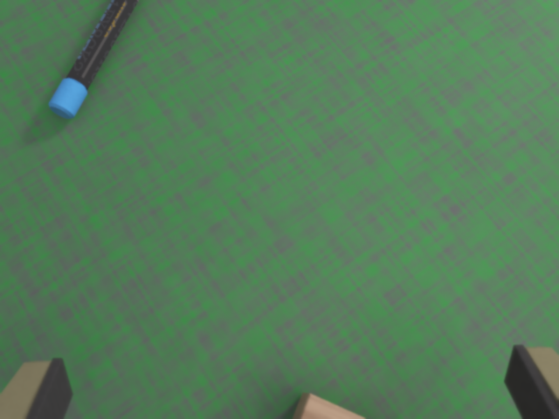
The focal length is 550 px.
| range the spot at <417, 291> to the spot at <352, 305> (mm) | 23 |
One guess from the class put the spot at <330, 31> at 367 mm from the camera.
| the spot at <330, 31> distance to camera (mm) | 222 |
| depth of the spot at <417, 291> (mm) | 190 |
